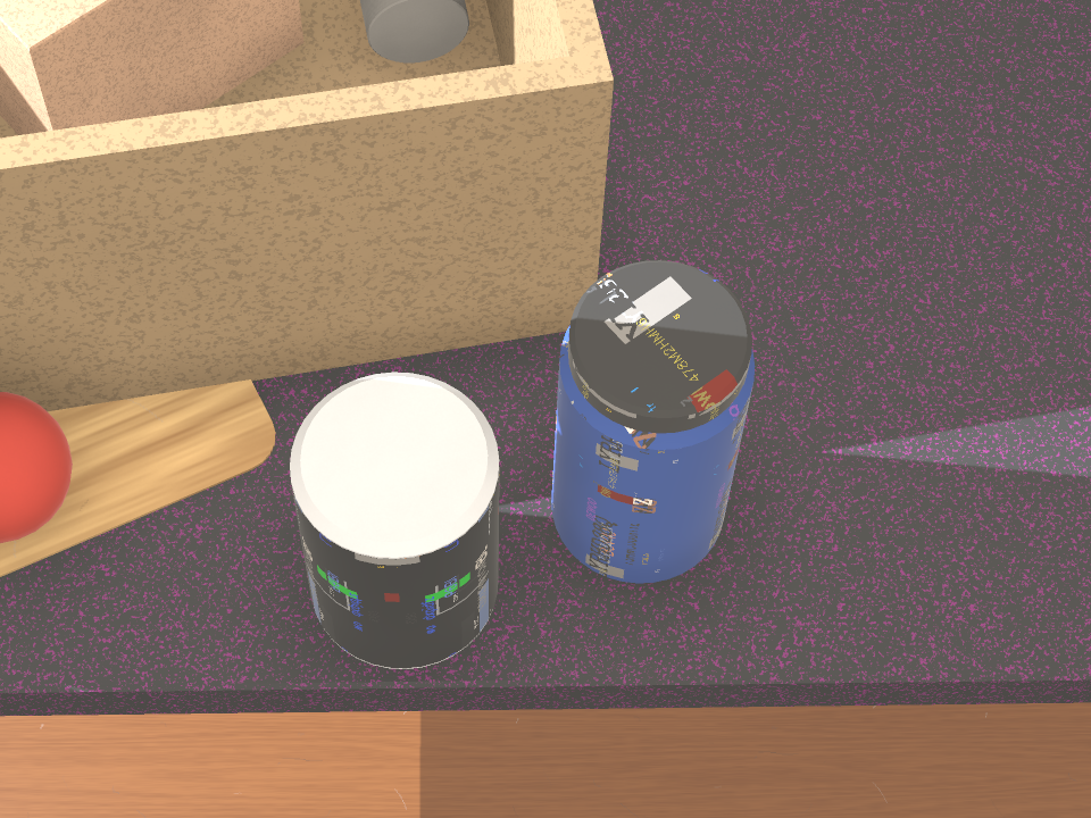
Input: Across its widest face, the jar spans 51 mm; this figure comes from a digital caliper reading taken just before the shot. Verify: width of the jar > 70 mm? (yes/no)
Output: No
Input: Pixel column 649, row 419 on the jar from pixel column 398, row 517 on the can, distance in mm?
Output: 70
